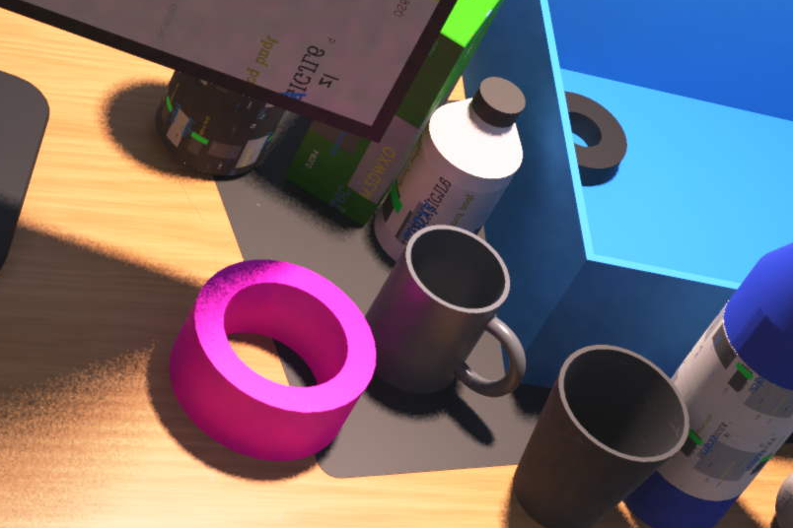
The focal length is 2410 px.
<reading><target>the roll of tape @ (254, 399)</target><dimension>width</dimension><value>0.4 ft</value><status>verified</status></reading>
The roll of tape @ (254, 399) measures 0.4 ft across.
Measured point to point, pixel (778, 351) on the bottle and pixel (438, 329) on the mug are 0.8 ft apart.
